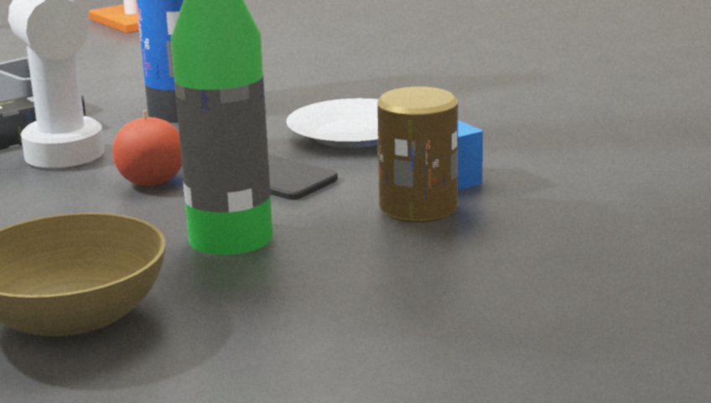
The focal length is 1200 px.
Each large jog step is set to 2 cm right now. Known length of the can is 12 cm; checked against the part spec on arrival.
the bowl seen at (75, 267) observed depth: 95 cm
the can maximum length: 12 cm
